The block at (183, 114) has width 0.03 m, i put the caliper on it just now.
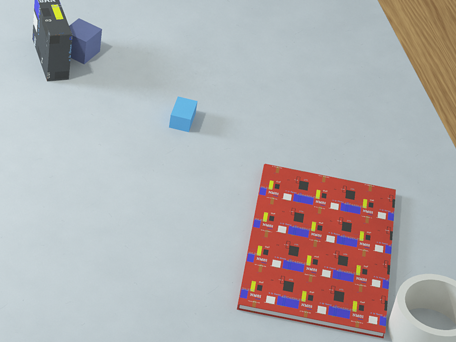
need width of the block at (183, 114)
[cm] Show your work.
True size = 3.0 cm (as stated)
There's nothing to calculate: the width is 3.0 cm.
